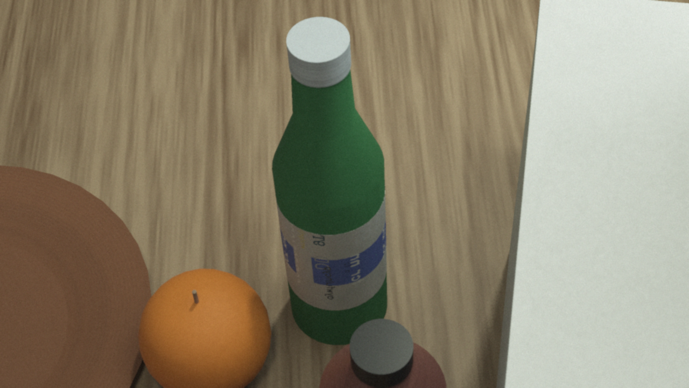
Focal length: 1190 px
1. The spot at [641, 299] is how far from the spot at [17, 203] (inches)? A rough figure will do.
18 inches
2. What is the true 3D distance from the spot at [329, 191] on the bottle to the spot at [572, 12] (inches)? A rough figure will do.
6 inches
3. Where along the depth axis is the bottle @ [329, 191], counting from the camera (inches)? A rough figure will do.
24 inches
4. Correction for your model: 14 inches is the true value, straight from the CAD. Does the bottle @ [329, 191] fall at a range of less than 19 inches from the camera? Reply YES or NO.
YES
